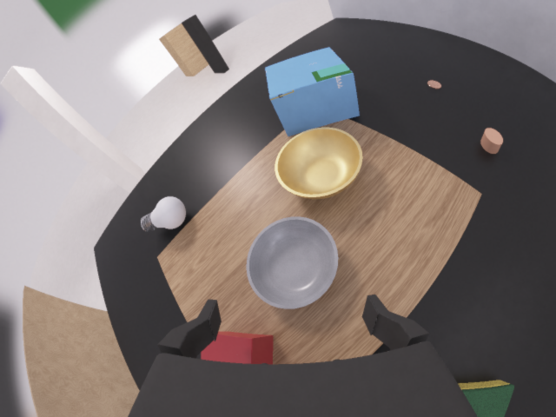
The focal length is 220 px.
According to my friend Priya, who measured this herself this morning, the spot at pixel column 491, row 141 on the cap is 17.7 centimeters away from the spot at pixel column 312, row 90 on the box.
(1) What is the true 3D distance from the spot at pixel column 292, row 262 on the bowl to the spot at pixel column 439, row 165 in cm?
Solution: 15 centimeters
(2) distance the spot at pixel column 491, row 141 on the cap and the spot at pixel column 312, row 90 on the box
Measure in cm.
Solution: 17.7 centimeters
